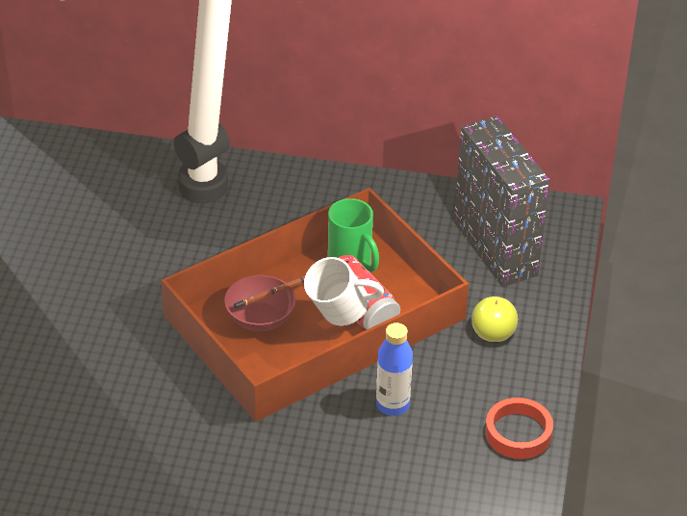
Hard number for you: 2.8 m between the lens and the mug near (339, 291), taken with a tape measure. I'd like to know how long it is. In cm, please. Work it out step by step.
Distance from the camera ≈ 280.0 cm (given)
Edges: (314, 263), (363, 312)
Size in pixels = √((363 - 314)² + (312 - 263)²) = 69 px
Focal length ≈ 1940 px
Physical size = distance from the camera × size in pixels / focal length = 280.0 × 69 / 1940 = 10.0 cm
